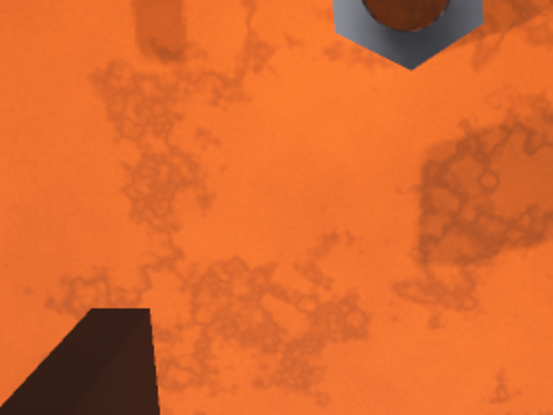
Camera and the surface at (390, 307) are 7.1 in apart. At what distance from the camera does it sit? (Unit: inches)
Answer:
7.1 in
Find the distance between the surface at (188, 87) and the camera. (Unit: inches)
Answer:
6.8 in
